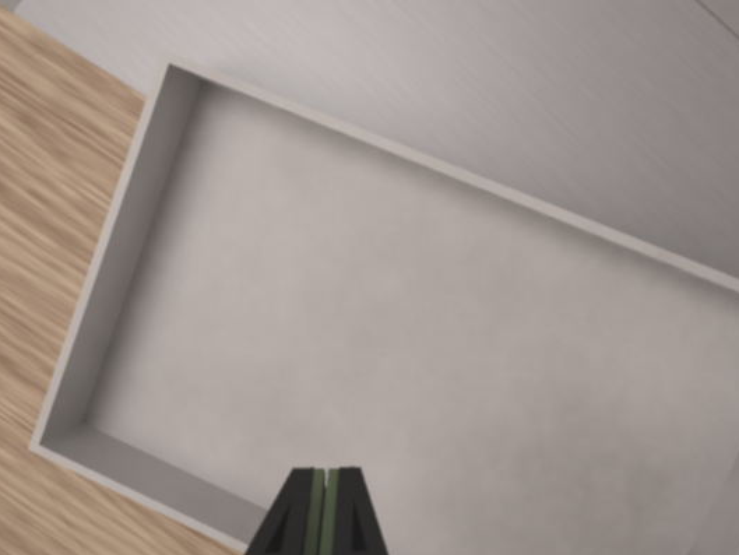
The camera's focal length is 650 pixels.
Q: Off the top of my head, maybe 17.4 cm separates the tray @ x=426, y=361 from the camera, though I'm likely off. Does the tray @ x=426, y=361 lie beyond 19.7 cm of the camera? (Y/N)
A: Y
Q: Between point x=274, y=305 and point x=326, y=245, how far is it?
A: It comes to 3.5 cm.
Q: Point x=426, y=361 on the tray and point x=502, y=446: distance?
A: approx 4.8 cm
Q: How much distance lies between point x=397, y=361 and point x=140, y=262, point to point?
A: Close to 12.4 cm.
